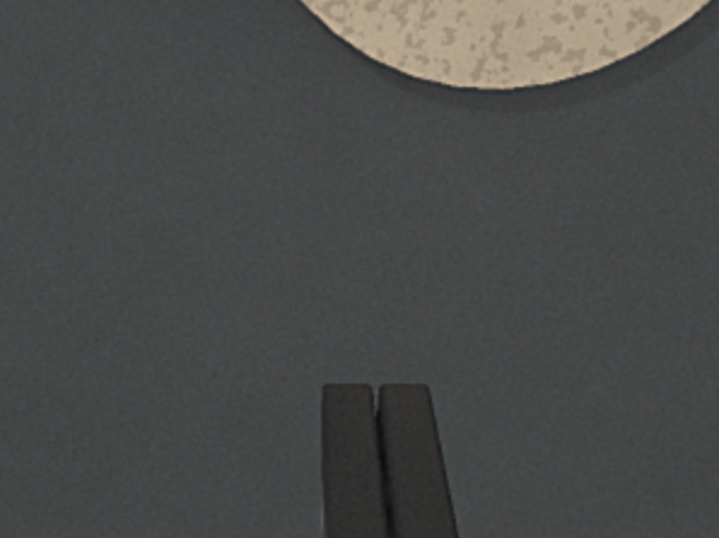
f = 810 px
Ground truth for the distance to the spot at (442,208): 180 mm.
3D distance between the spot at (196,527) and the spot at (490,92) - 146 mm
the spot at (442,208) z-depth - 180 mm
